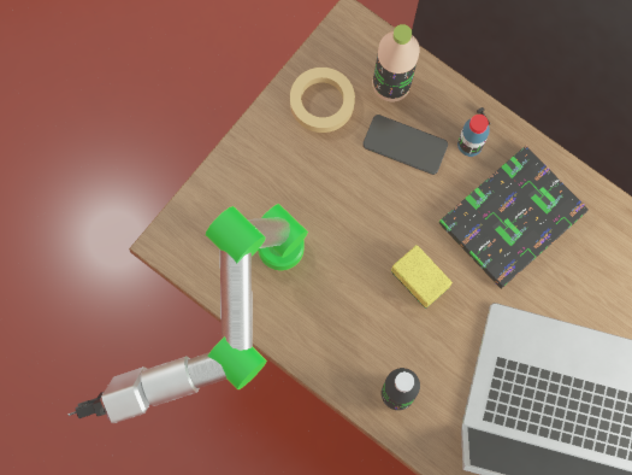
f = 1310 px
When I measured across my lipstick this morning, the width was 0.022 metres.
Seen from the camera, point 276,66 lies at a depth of 3.38 metres.
